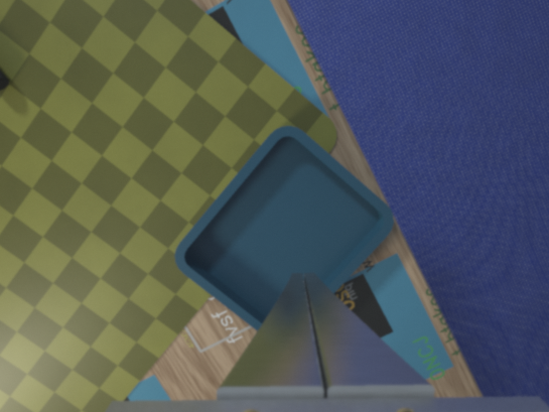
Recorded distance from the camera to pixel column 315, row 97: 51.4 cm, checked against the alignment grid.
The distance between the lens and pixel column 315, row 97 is 51.4 cm.
